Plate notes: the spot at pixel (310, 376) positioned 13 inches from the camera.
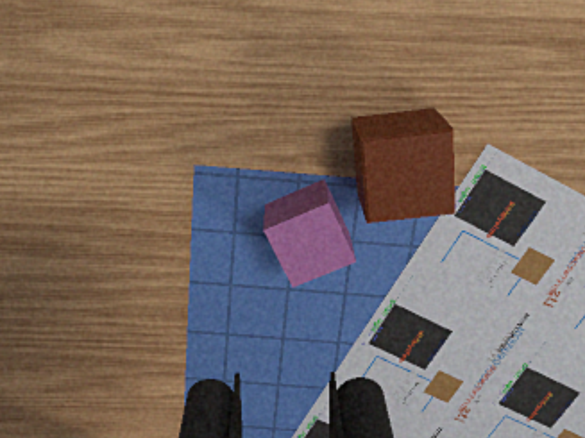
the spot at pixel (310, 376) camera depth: 13 inches.
